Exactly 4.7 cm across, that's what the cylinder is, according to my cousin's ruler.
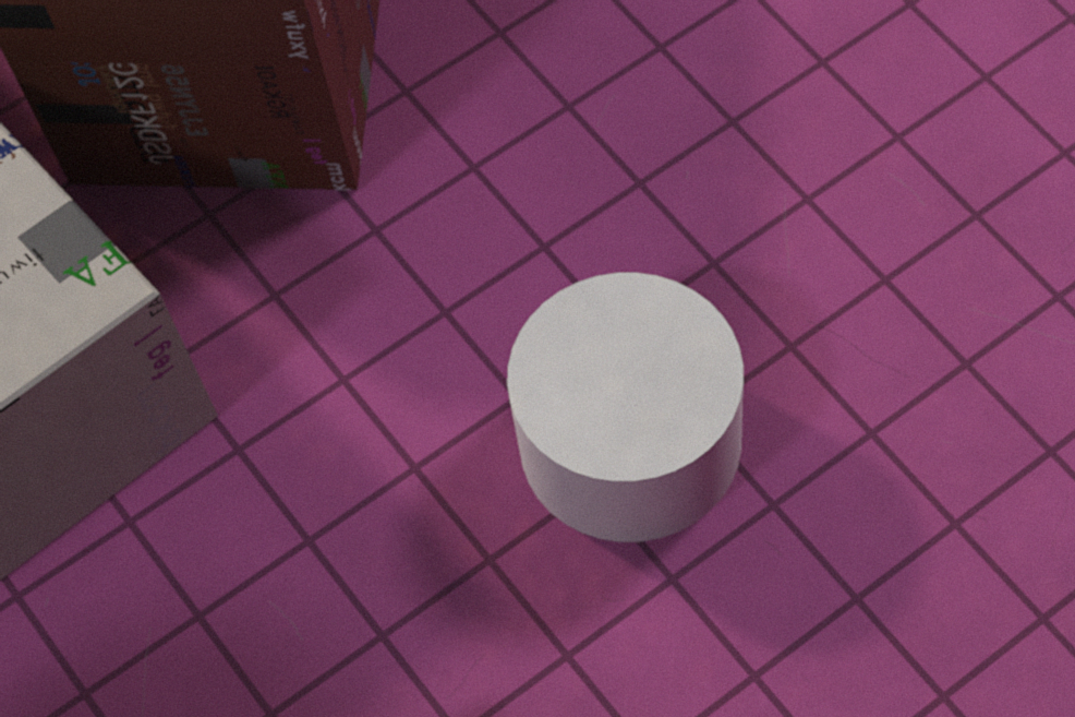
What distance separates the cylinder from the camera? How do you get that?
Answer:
True span ≈ 4.7 cm (given)
Opposite edges: (511, 407), (741, 407)
Apparent span = 741 − 511 = 230 px
Focal length ≈ 2050 px
Depth = focal length × true span / apparent span = 2050 × 4.7 / 230 = 41.9 cm
